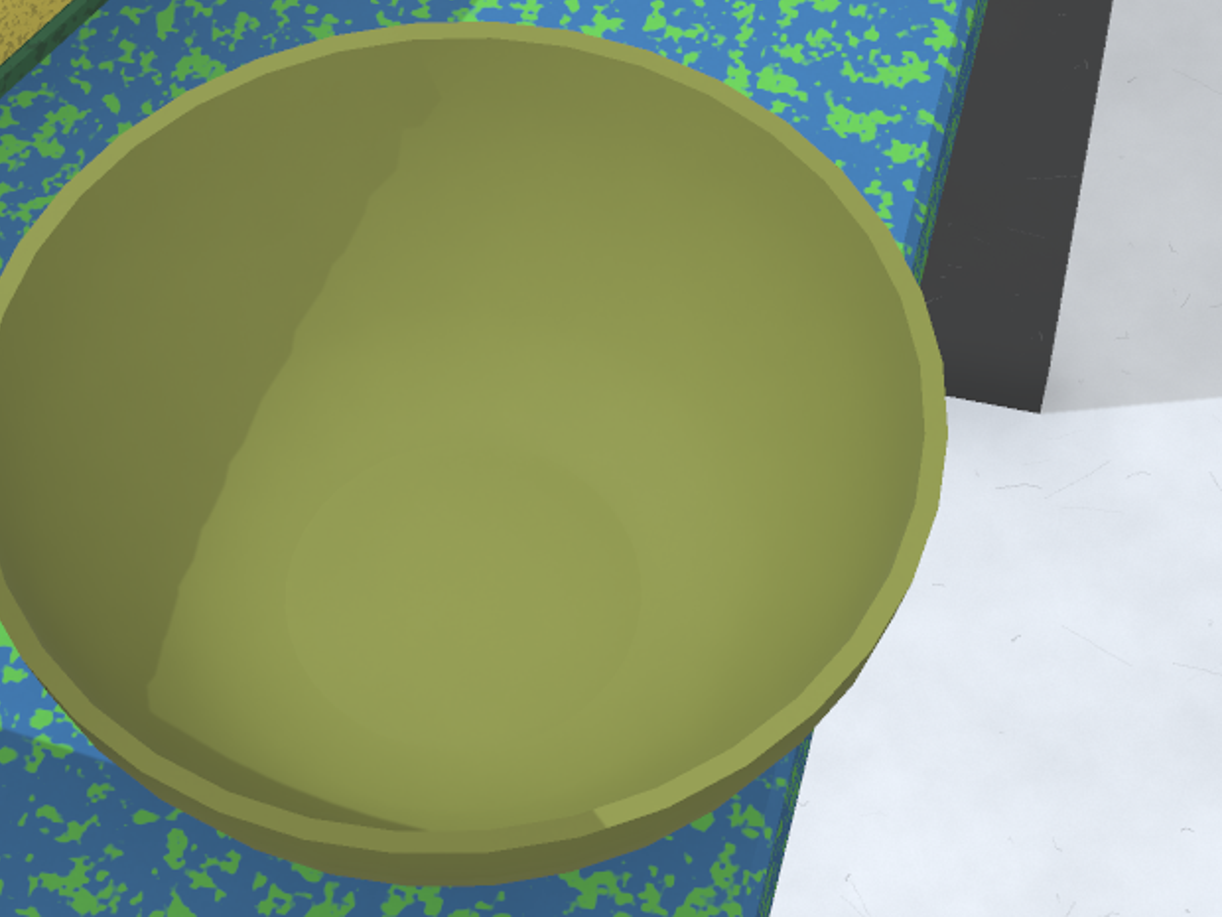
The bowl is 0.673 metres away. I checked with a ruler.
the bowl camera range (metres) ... 0.673
